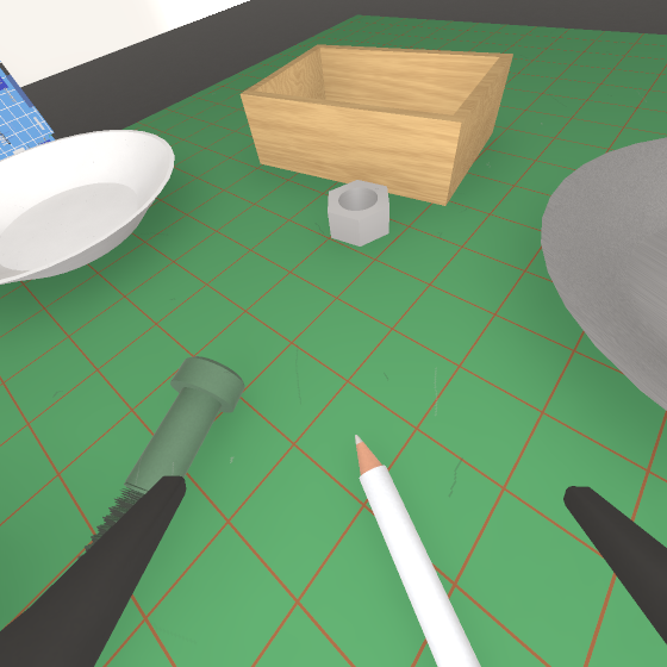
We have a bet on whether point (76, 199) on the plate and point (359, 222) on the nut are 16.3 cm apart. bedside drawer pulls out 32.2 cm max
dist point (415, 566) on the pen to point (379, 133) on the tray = 19.4 cm
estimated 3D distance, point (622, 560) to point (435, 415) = 6.1 cm
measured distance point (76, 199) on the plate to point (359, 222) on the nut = 21.1 cm
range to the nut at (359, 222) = 16.5 cm
